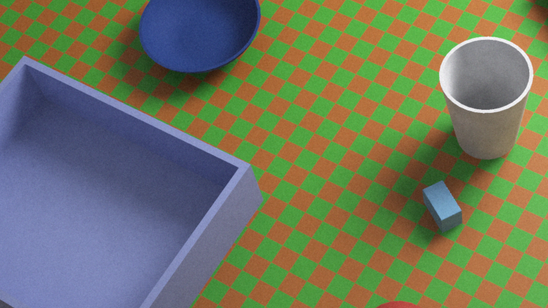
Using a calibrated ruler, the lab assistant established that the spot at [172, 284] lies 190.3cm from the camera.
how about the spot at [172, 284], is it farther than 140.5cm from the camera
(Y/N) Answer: Y
